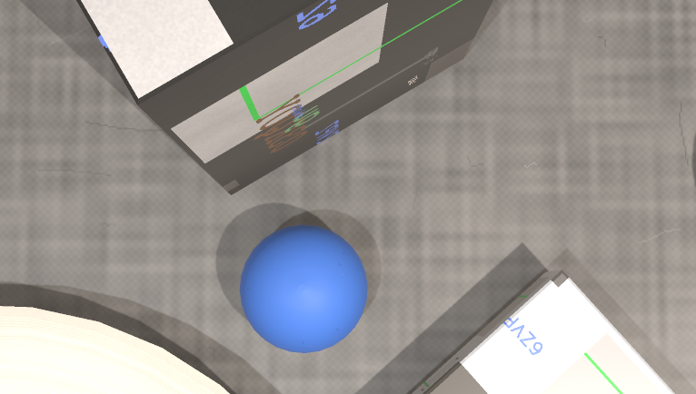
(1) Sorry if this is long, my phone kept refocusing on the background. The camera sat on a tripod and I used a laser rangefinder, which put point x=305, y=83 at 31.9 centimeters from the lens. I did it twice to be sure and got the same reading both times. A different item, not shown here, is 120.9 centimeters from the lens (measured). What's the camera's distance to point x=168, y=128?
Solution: 27.7 centimeters
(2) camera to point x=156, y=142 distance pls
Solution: 44.8 centimeters
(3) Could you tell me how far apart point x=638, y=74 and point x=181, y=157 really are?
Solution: 18.8 centimeters
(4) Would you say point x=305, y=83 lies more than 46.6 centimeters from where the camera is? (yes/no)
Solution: no
